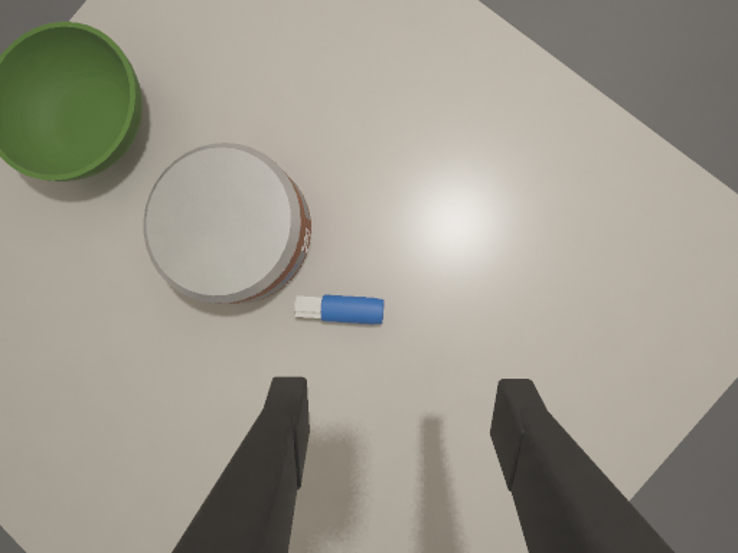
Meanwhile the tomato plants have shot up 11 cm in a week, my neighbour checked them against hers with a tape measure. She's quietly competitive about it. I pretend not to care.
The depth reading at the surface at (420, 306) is 25 cm.
